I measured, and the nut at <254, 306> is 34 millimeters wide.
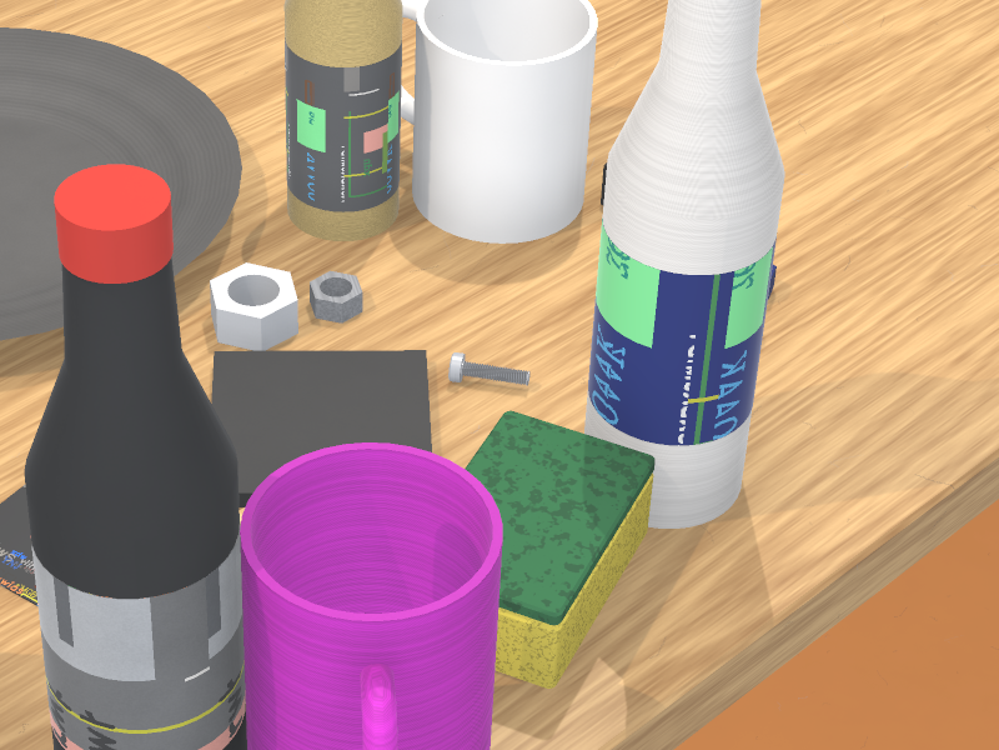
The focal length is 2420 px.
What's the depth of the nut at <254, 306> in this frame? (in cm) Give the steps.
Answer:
Physical span = 3.4 cm, as given
Edges: (211, 306), (297, 306)
Span in pixels = 297 - 211 = 86 px
Depth = focal length * physical span / span in pixels = 2420 * 3.4 / 86 = 95.7 cm
